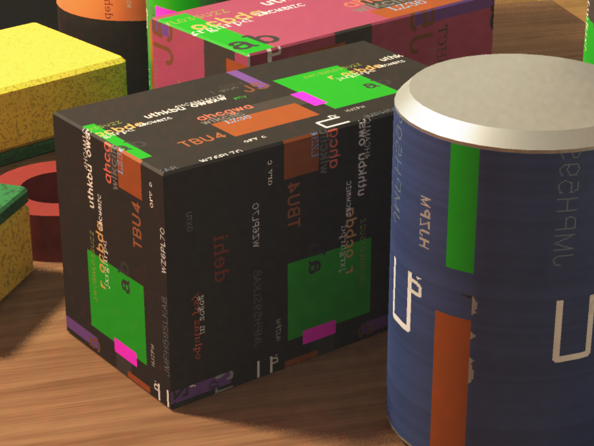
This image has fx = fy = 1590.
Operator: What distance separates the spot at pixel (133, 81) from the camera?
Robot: ~76.2 cm
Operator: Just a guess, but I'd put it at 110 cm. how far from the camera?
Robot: ~76.2 cm
